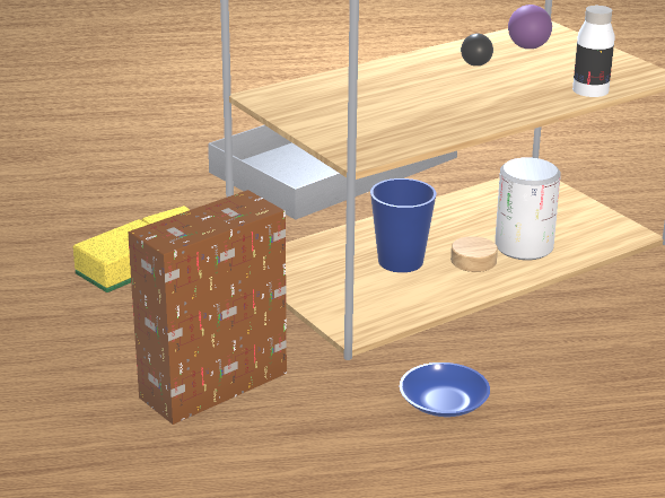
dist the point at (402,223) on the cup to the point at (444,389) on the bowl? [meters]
0.25m
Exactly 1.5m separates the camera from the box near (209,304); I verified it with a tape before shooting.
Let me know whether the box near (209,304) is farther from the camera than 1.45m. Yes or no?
yes
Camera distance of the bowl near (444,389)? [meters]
1.59m
